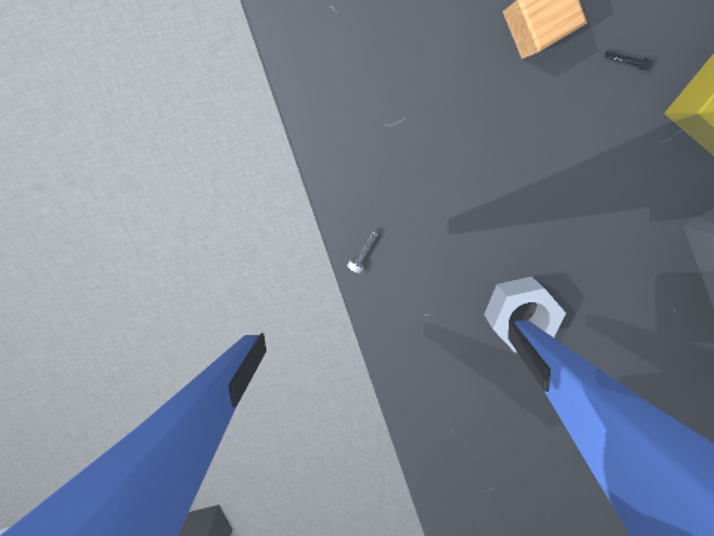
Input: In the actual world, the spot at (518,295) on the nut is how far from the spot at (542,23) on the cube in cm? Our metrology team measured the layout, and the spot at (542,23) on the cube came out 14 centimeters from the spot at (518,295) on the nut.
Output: 14
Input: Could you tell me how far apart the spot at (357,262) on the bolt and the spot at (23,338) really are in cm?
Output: 123.7
